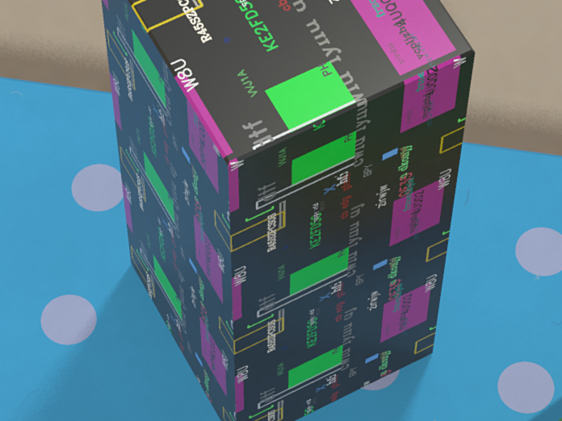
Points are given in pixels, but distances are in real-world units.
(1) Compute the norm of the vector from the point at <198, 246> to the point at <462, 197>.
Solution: 15.2 cm
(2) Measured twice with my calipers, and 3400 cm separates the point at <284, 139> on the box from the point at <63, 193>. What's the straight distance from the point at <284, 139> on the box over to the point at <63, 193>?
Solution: I think there's been a mix-up: it looks like 21.3 cm, not 3400 cm.
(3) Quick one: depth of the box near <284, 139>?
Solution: 59.3 cm
